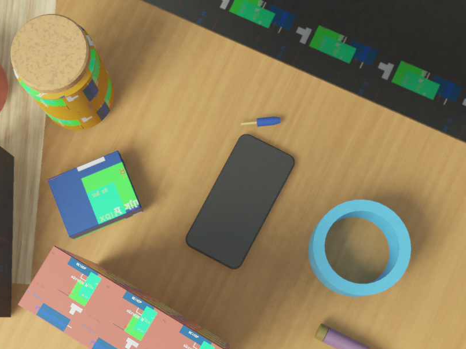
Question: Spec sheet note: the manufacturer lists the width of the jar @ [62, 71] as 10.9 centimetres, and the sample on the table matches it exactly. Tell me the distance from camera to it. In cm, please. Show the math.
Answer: Real size = 10.9 cm (as stated)
Endpoints: (26, 90), (98, 54)
Apparent size = √((98 - 26)² + (90 - 54)²) = 80 px
Focal length ≈ 750 px
Distance = focal length · real size / apparent size = 750 · 10.9 / 80 = 102.2 cm
